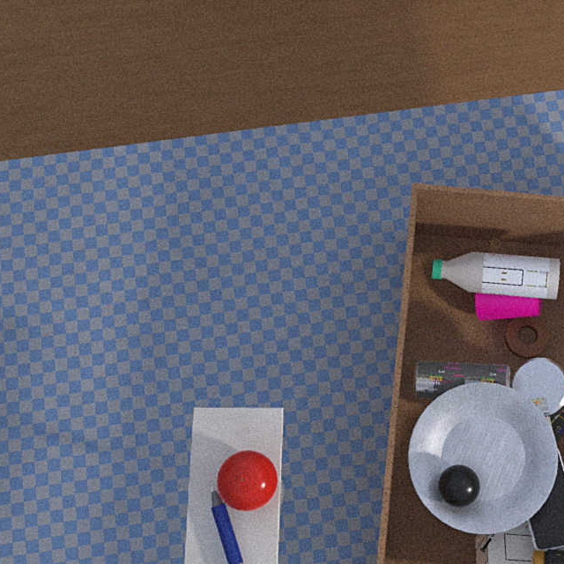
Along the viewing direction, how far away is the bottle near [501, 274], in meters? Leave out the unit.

1.4

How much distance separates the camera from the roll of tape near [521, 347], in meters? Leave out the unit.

1.4

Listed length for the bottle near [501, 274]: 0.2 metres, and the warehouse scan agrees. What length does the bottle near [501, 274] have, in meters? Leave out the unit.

0.2

